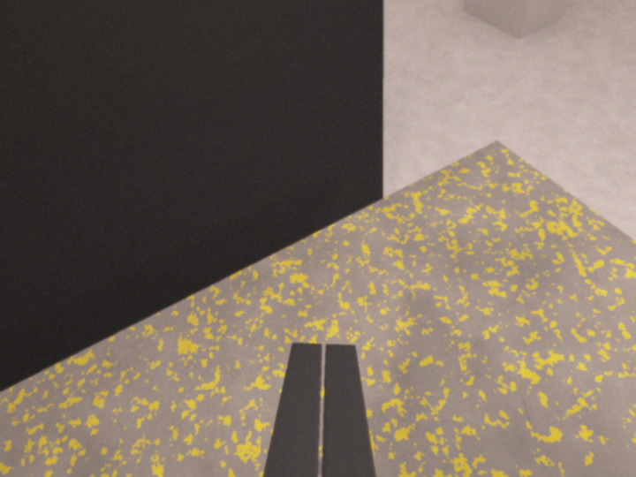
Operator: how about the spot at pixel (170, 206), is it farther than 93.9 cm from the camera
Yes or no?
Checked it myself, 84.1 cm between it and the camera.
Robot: no
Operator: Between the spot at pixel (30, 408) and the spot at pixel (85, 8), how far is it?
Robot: 53 cm
